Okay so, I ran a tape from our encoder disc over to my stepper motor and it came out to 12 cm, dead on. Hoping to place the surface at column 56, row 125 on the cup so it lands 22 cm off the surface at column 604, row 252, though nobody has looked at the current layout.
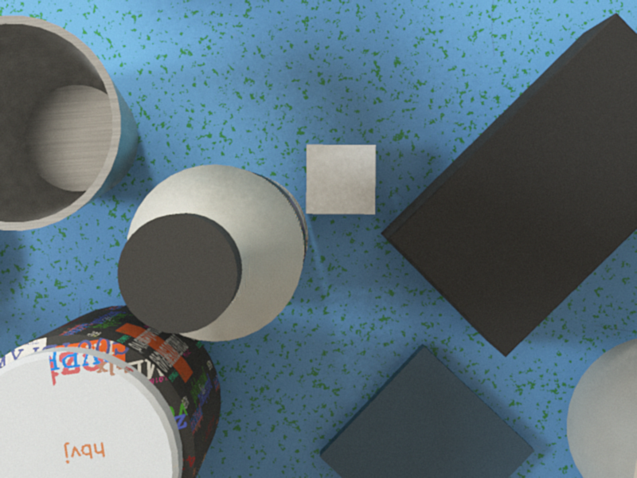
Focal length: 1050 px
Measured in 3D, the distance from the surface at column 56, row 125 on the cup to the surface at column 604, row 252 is 25 cm.
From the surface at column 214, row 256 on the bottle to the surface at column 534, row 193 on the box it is 21 cm.
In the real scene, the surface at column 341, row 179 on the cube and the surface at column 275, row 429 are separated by 13 cm, point to point.
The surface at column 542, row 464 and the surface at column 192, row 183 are 25 cm apart.
